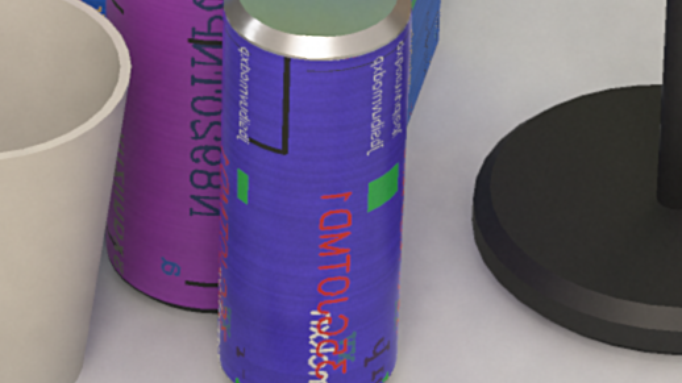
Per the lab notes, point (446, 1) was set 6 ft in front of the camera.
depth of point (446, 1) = 6 ft
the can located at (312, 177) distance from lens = 5 ft
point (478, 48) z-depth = 6 ft
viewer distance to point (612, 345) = 5 ft
